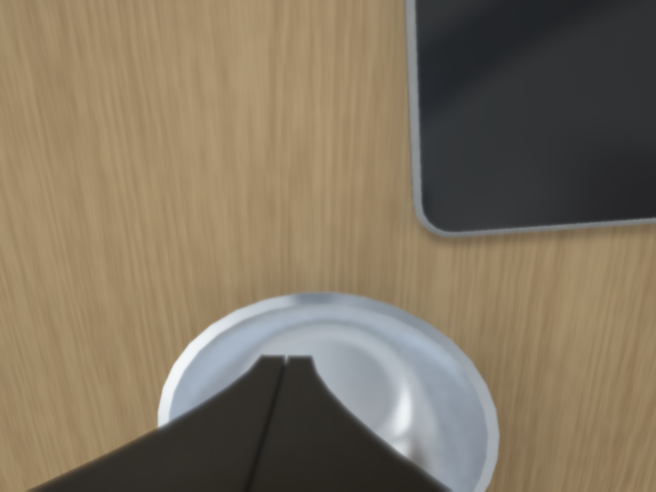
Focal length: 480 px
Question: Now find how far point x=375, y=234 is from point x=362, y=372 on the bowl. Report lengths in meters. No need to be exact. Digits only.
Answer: 0.05

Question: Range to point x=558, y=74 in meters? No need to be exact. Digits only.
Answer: 0.12

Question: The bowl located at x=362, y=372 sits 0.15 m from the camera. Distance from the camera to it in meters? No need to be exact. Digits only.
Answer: 0.15

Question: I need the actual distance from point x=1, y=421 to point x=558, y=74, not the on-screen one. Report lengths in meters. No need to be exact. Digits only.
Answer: 0.21

